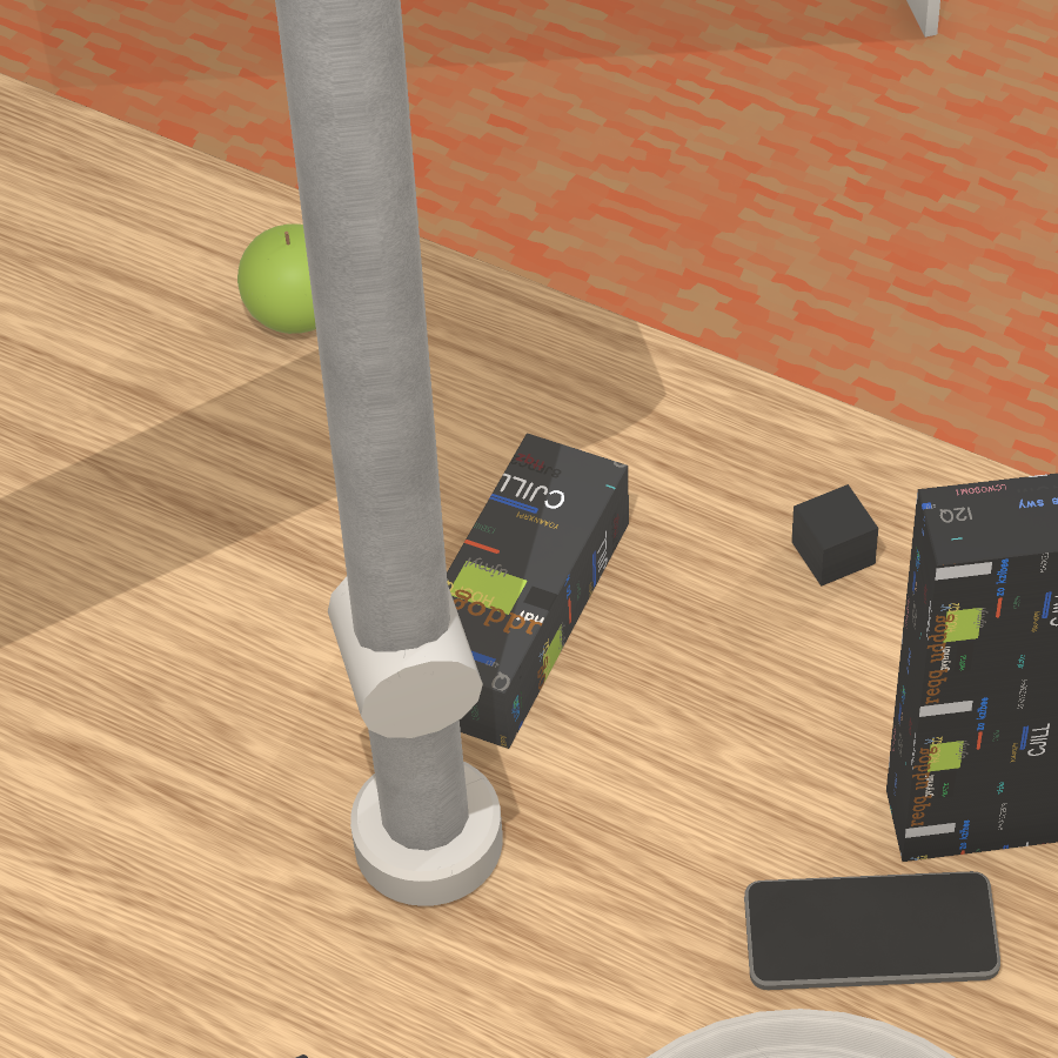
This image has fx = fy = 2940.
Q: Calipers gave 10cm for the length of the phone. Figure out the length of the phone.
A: 10cm.
